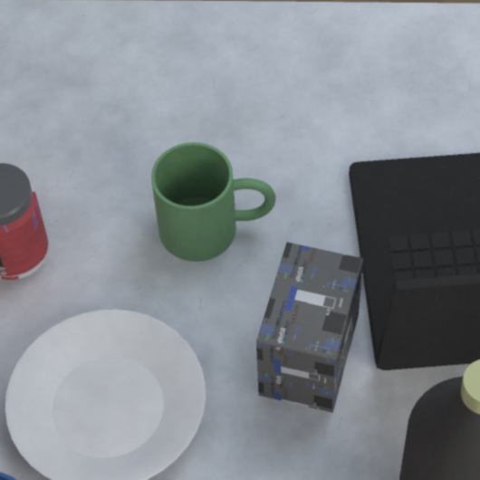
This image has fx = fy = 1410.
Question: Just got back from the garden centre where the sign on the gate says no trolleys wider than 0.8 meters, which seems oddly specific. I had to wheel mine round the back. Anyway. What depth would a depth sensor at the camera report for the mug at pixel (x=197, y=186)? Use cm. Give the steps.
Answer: True size ≈ 8.8 cm
Endpoints: (159, 232), (232, 168)
Size in the image = √((232 − 159)² + (232 − 168)²) = 97 px
Depth = focal length × true size ÷ size in the image = 1410 × 8.8 ÷ 97 = 127.9 cm
